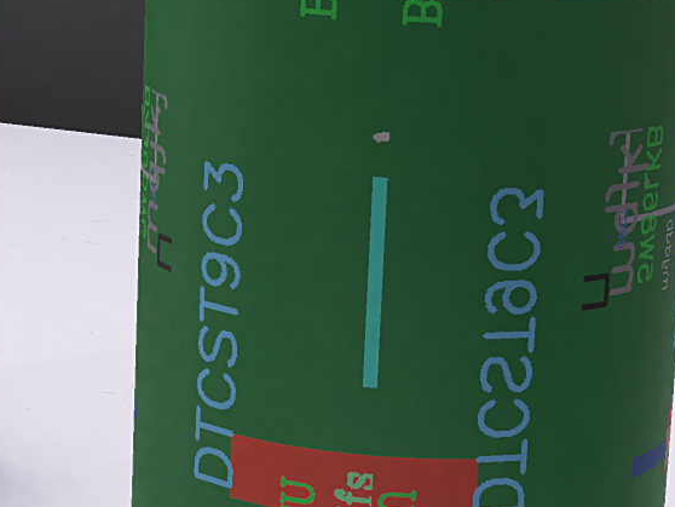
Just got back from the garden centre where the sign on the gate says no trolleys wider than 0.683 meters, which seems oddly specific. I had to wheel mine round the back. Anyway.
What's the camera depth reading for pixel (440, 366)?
0.331 meters
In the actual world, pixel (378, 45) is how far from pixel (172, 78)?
0.033 meters
